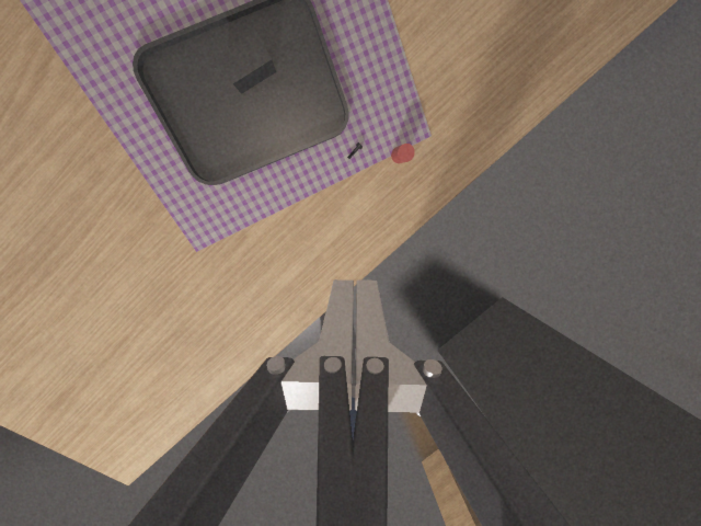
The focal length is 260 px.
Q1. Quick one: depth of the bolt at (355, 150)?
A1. ~14 inches

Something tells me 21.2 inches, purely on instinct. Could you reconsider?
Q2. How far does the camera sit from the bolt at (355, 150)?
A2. ~14 inches

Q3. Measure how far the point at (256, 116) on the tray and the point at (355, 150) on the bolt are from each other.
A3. ~5.2 inches

